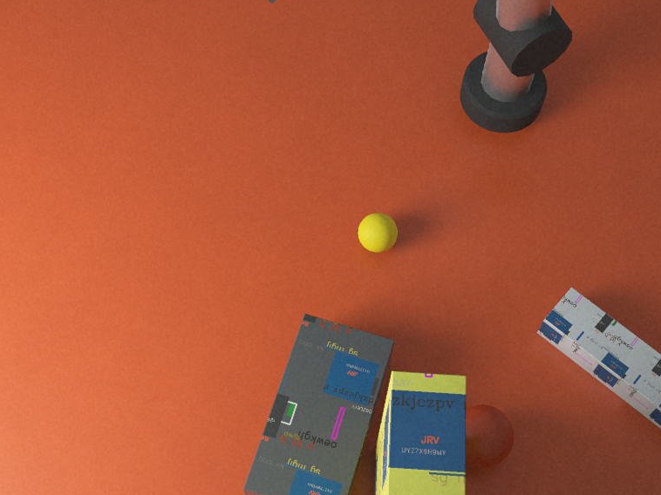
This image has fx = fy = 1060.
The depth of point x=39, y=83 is 1.161 m.
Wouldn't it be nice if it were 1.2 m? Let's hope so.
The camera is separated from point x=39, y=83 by 1.161 m.
